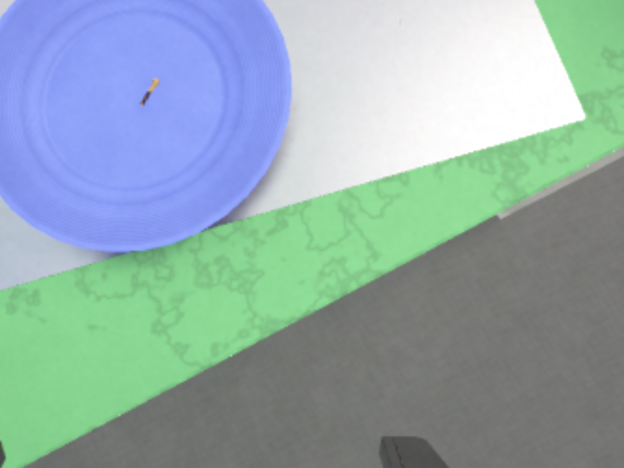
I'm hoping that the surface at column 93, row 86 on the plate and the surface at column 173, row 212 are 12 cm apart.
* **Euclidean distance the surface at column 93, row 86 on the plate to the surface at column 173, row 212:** 10.3 cm
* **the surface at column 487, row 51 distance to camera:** 34.5 cm
